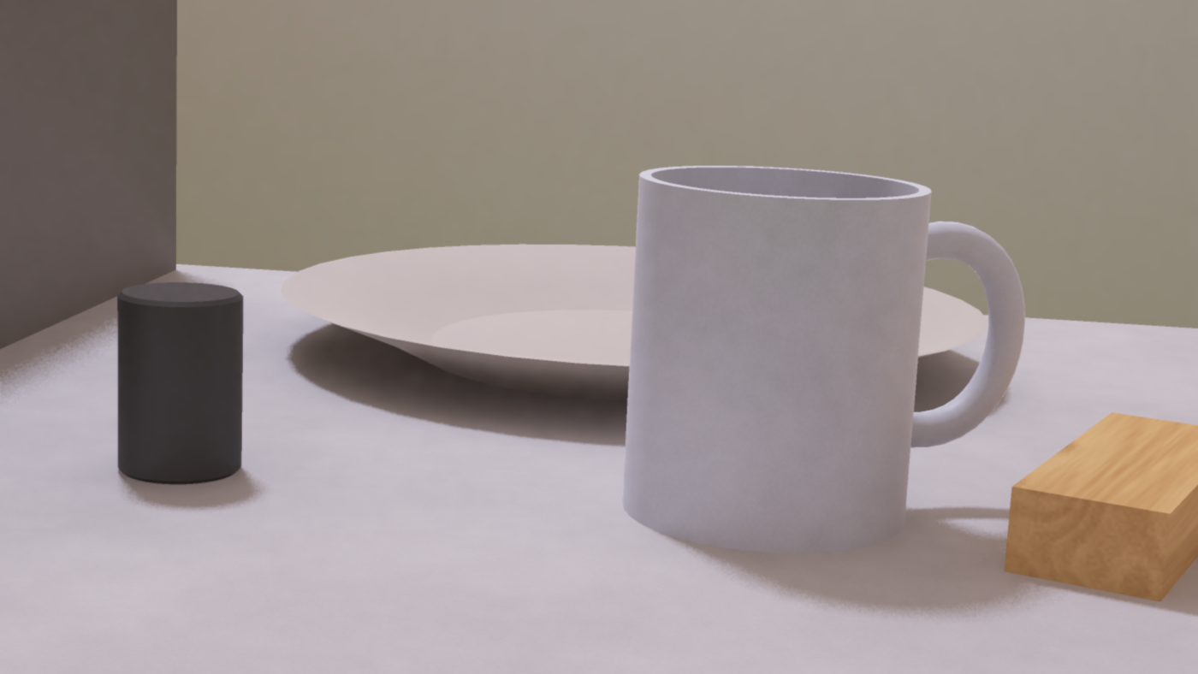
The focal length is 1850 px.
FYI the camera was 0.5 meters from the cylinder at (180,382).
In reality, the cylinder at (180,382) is 0.03 meters wide.
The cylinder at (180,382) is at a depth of 0.5 meters.
